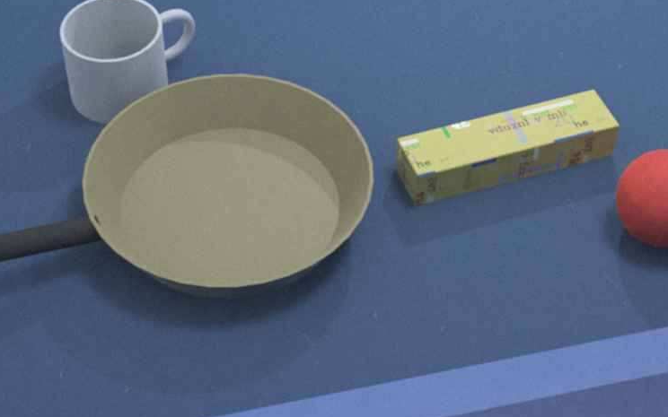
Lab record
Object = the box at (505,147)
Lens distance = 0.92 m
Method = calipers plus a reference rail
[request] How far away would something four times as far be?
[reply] 3.68 m
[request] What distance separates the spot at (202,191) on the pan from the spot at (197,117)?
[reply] 0.063 m
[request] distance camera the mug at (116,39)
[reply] 1.002 m
